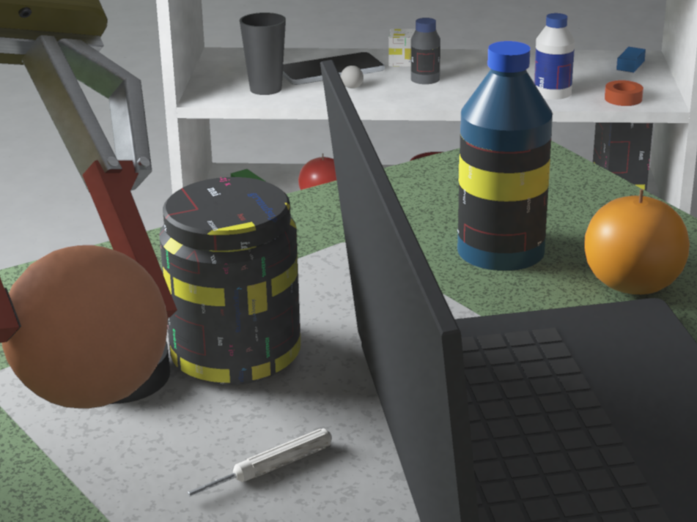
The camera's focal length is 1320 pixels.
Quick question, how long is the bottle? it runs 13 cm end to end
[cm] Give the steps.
Actual span = 13.0 cm (from the question)
Answer: 13.0 cm
